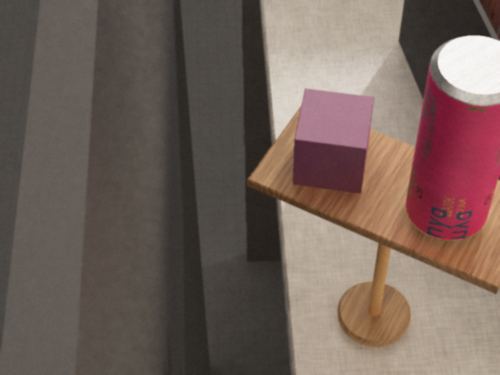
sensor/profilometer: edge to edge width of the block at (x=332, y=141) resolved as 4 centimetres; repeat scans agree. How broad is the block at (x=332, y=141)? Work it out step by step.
True span ~ 4.0 cm (as stated)
No estimate is needed, so the answer is 4.0 cm.
